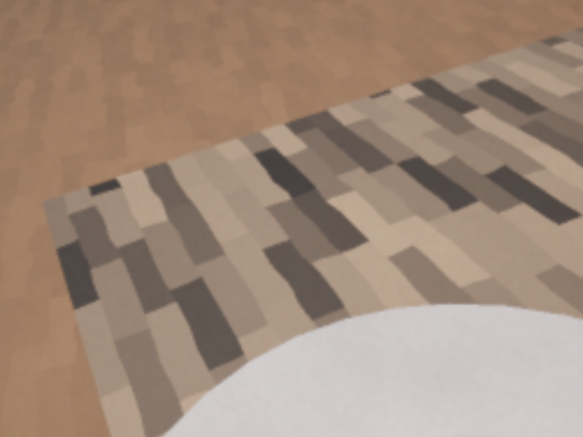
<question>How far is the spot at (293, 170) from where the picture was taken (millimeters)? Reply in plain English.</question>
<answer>Roughly 326 mm from the viewpoint.</answer>
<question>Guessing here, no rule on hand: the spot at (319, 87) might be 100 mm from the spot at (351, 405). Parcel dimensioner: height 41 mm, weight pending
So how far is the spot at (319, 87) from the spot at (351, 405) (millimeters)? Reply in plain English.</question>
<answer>About 254 mm apart.</answer>
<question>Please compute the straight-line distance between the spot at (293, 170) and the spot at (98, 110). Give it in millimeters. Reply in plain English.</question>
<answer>That's roughly 159 mm.</answer>
